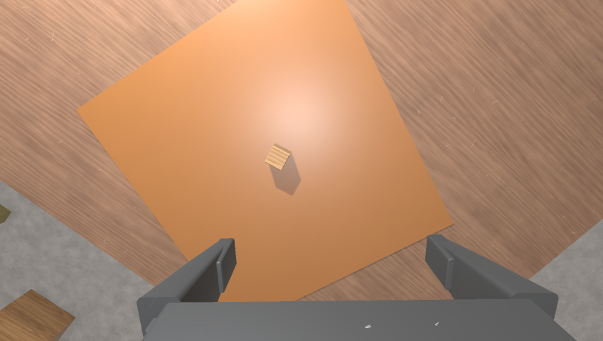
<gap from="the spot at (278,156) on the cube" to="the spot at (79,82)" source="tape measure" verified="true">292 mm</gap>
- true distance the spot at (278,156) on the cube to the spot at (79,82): 292 mm.
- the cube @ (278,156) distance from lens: 378 mm.
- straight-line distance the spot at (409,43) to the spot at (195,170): 341 mm.
